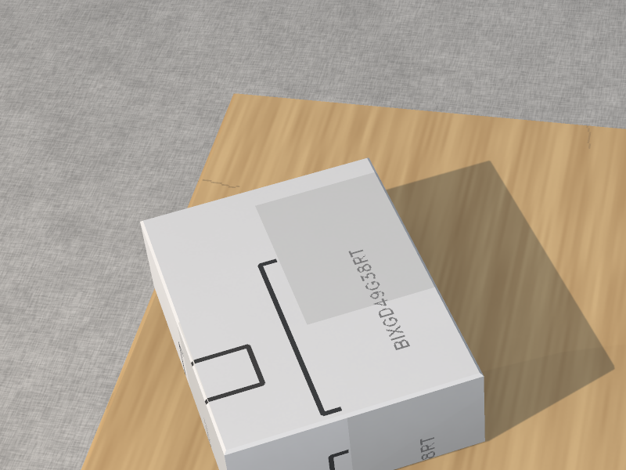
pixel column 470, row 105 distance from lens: 76 inches
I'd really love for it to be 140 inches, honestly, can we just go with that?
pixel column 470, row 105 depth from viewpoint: 76 inches
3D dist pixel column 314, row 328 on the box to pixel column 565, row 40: 63 inches
